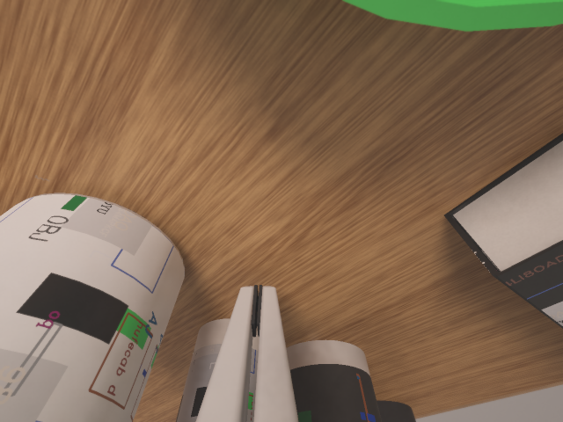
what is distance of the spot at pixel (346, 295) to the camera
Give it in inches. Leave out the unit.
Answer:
5.6
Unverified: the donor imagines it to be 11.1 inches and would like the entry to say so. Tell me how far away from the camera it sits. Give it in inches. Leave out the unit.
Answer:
5.6
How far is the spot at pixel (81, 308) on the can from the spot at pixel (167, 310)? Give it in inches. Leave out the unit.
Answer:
1.4
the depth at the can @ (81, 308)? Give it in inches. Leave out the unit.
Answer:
2.8
